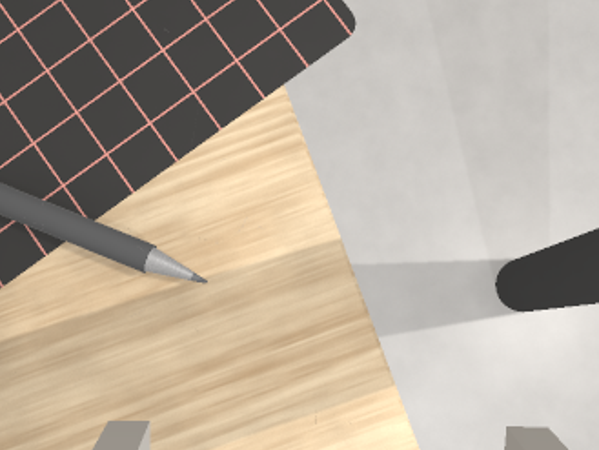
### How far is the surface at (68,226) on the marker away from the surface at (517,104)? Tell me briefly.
They're about 1030 millimetres apart.

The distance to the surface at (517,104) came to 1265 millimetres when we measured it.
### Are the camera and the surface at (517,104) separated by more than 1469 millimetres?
No

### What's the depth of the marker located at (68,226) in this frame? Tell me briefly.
385 millimetres.

